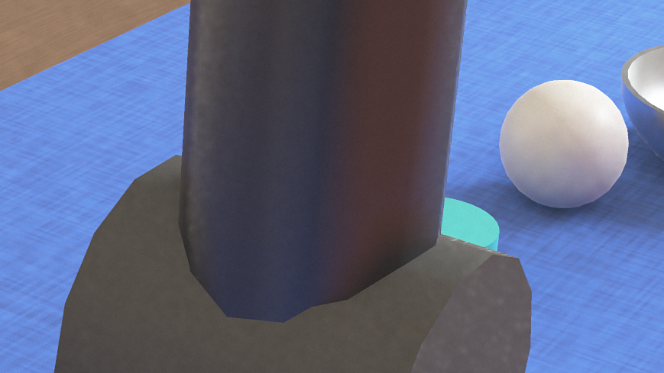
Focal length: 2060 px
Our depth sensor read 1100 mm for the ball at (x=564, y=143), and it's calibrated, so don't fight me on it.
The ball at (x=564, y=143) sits 1100 mm from the camera.
